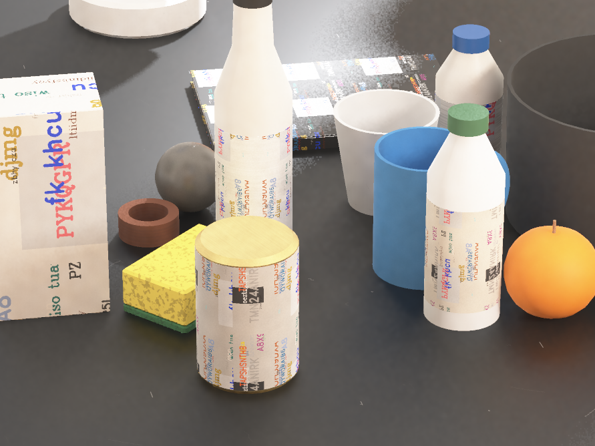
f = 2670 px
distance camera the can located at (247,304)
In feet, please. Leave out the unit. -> 6.2
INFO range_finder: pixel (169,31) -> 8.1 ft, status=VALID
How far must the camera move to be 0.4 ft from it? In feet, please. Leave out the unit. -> 7.7
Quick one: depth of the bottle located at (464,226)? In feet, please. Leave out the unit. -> 6.4
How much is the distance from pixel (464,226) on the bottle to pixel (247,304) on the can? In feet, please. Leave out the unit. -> 0.6
